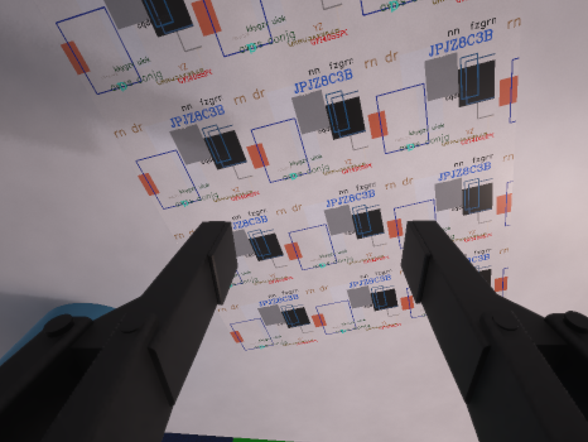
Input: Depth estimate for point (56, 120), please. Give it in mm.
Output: 159
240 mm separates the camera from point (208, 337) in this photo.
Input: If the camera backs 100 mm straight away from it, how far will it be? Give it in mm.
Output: 340
